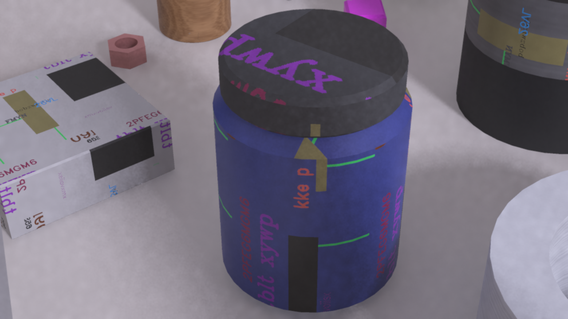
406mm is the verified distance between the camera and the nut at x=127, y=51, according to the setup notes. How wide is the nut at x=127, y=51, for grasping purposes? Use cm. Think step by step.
Distance from the camera ~ 40.6 cm (given)
Edge pixels: (109, 53), (145, 48)
Size in pixels = sqrt((145 - 109)**2 + (53 - 48)**2) = 36 px
Focal length ~ 880 px
Physical size = distance from the camera * size in pixels / focal length = 40.6 * 36 / 880 = 1.7 cm
